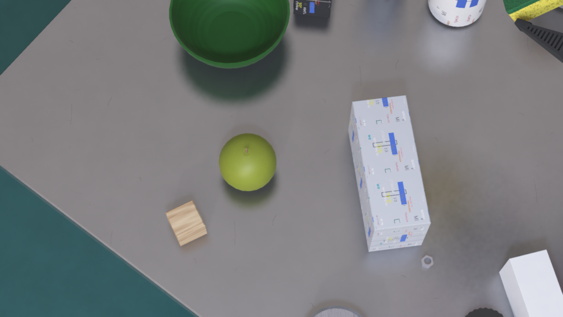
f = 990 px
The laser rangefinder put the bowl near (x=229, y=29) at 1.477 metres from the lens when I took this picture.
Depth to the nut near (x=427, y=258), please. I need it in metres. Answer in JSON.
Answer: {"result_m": 1.345}
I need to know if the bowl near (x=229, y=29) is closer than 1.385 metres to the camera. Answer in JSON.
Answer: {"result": false}
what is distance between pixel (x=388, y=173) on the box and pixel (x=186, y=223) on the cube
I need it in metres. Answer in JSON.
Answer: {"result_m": 0.278}
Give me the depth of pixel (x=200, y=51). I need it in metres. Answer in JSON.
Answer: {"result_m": 1.448}
